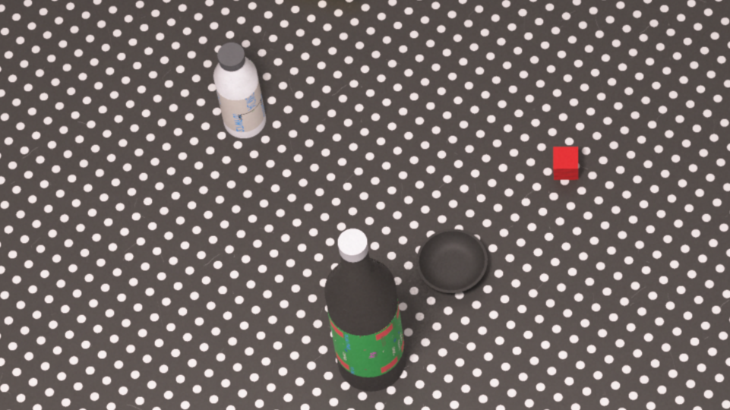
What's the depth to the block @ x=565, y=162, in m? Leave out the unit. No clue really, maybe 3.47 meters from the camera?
3.69

